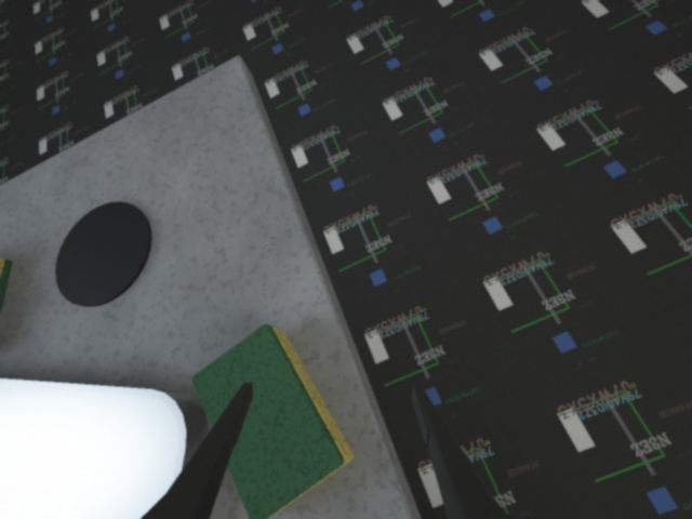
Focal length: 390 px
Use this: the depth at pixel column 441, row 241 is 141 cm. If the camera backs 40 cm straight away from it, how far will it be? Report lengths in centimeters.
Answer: 181 cm
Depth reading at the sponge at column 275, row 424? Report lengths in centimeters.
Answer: 27 cm
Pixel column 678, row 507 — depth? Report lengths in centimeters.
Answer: 101 cm
